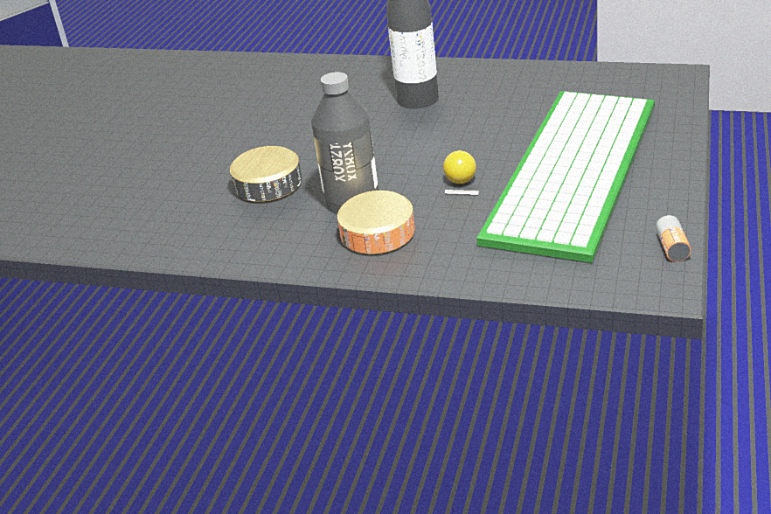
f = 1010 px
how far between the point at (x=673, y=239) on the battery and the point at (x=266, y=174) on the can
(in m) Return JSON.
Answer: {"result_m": 0.488}
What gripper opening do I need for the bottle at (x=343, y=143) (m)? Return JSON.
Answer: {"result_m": 0.064}
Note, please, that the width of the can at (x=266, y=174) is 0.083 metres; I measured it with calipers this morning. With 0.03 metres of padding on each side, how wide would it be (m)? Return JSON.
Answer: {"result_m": 0.143}
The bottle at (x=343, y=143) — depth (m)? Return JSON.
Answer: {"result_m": 1.146}
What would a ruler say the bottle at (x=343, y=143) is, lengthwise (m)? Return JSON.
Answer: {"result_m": 0.148}
